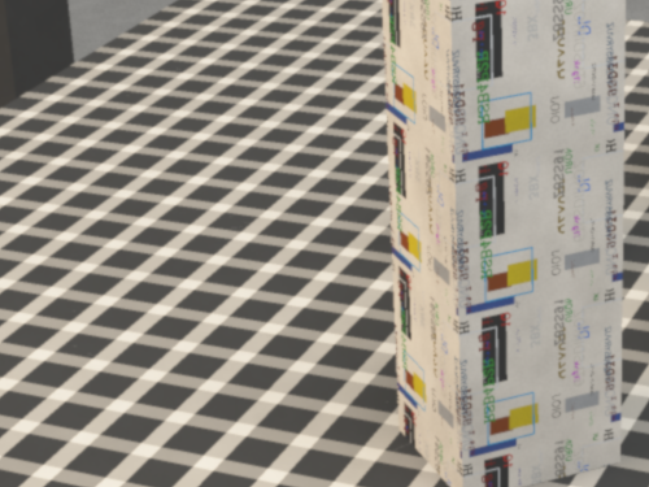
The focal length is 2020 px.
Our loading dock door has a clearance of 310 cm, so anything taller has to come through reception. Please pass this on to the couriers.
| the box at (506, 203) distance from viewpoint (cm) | 77.6 |
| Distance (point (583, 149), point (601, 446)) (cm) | 13.4 |
